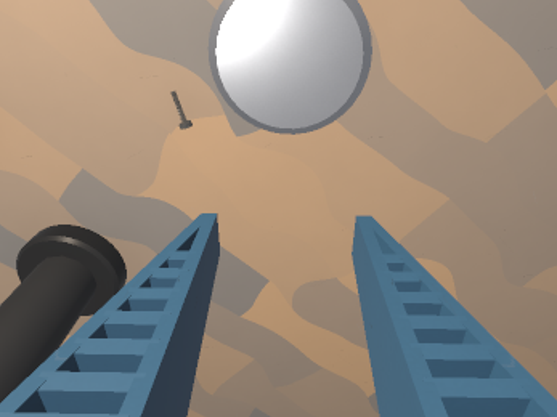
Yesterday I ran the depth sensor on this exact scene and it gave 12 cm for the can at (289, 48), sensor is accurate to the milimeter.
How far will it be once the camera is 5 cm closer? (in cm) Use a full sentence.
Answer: That would be 7 cm.
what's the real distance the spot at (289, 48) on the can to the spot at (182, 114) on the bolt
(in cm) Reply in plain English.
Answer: Straight-line distance, the spot at (289, 48) on the can to the spot at (182, 114) on the bolt: 12.1 cm.
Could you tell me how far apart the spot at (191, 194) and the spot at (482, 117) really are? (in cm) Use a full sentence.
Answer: Between the spot at (191, 194) and the spot at (482, 117), the distance is 17.8 cm.
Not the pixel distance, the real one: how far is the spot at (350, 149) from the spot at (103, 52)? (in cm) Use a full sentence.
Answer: The straight-line distance between the spot at (350, 149) and the spot at (103, 52) is 14.8 cm.
